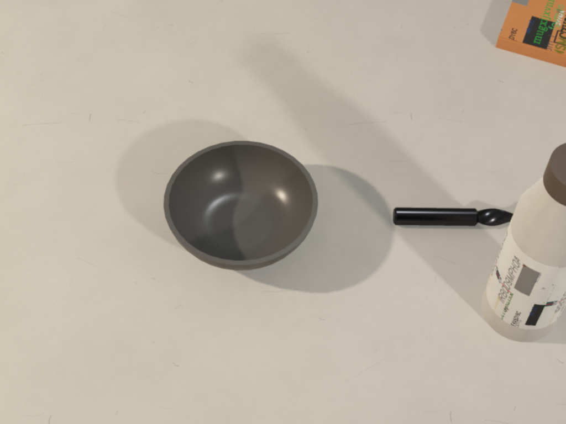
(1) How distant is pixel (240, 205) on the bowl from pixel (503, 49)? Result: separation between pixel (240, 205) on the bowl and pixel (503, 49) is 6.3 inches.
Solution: 6.3 inches
